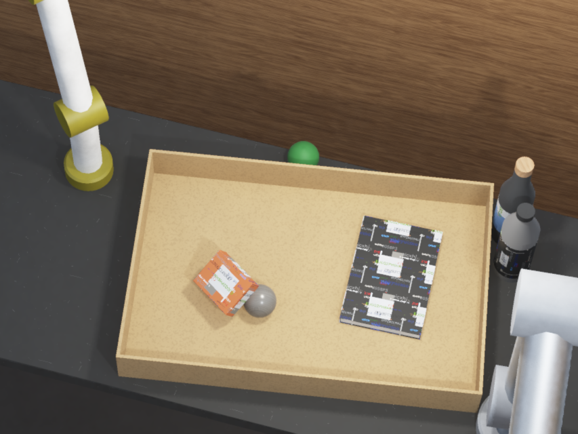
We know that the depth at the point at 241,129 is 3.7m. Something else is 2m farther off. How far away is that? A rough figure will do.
It works out to 5.7m.
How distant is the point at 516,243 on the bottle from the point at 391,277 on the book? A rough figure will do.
0.2m
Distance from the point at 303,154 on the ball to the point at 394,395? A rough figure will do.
0.4m
